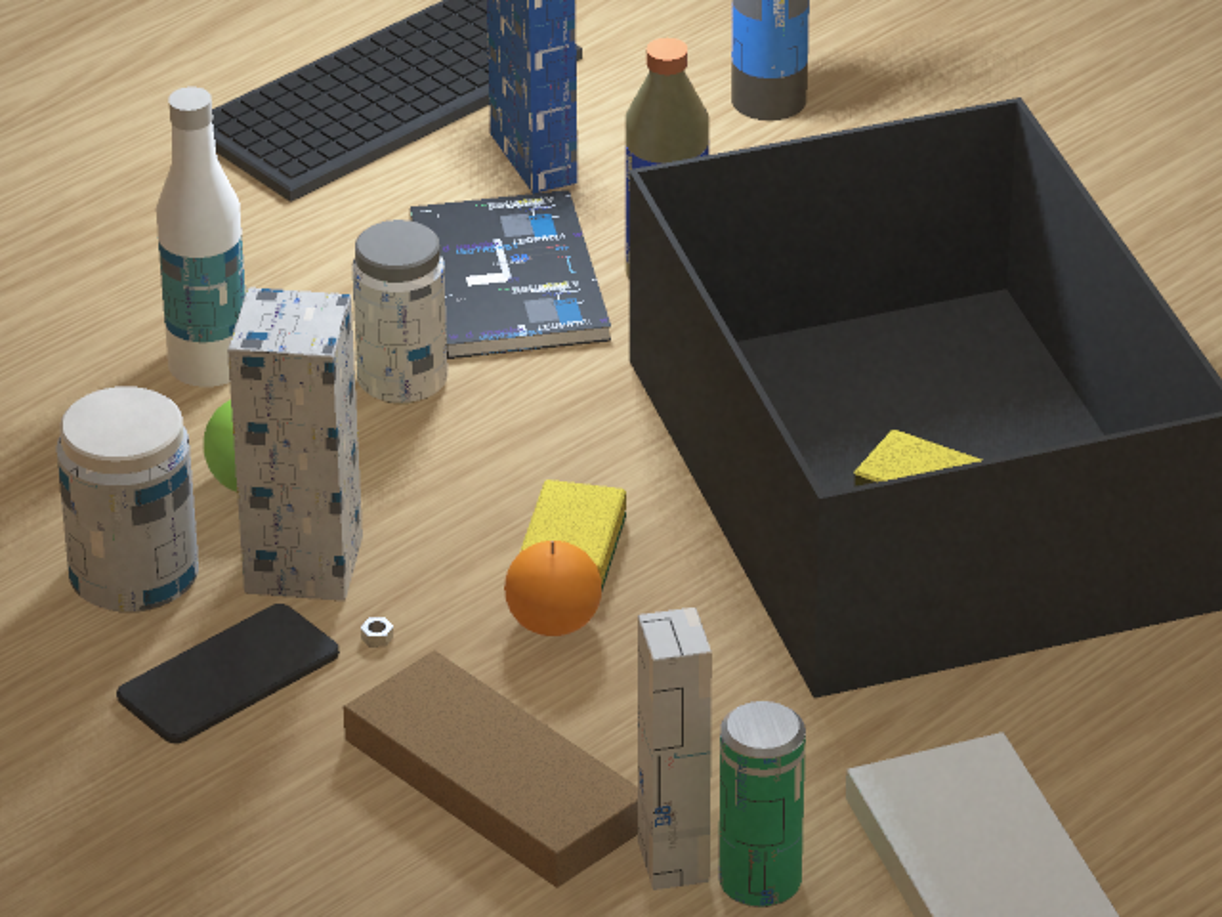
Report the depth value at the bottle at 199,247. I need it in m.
~3.37 meters.

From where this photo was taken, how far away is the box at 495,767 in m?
~3.07 meters.

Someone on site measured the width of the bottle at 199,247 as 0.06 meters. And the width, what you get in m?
0.06 meters.

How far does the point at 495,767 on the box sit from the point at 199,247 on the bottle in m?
~0.53 meters.

